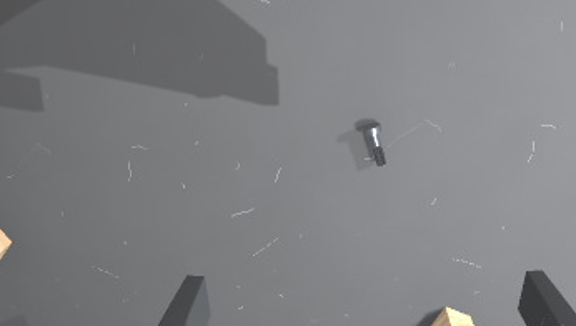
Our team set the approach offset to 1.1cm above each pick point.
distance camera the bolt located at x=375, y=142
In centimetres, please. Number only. 26.9
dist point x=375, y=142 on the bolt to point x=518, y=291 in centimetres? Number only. 15.4
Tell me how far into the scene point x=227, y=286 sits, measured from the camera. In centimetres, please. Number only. 32.3
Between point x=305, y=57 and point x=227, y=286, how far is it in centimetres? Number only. 16.2
